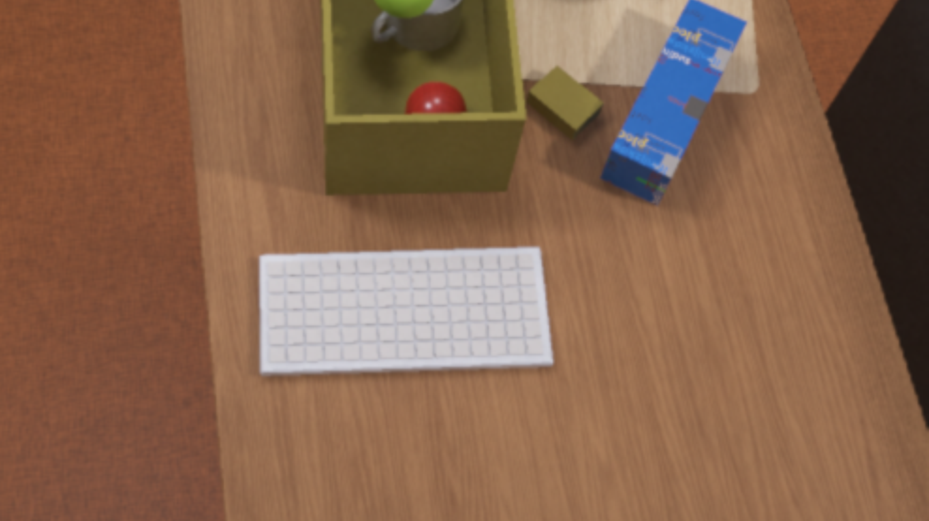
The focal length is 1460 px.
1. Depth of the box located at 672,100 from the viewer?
1.58 meters
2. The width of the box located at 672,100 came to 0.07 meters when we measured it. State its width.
0.07 meters
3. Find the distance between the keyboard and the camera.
1.53 meters
